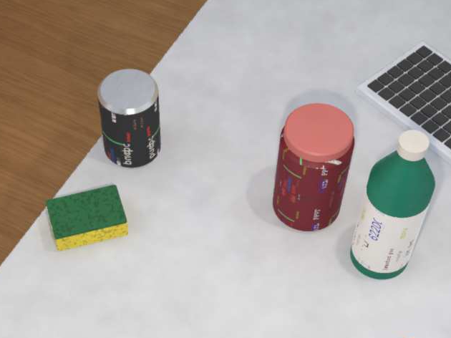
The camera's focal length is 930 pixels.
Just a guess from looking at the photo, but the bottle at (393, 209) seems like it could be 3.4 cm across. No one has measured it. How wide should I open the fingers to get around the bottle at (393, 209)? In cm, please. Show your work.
Distance from the camera ≈ 99.5 cm
Endpoints: (364, 194), (424, 214)
Size in the image = sqrt((424 - 364)^2 + (214 - 194)^2) = 63 px
Actual size = distance from the camera * size in the image / focal length = 99.5 * 63 / 930 = 6.7 cm
